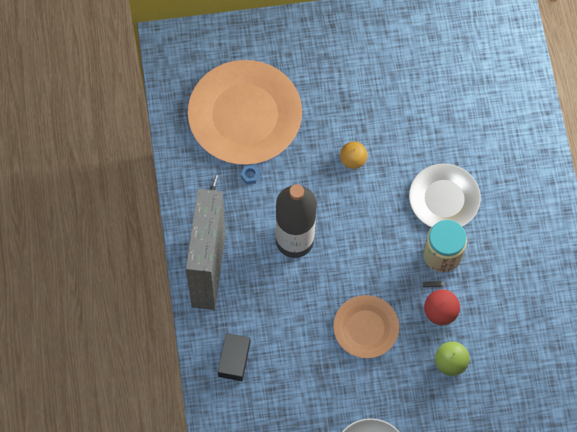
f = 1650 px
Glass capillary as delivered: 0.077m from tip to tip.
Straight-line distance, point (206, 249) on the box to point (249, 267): 0.3m.
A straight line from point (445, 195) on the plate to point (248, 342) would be 0.6m long.
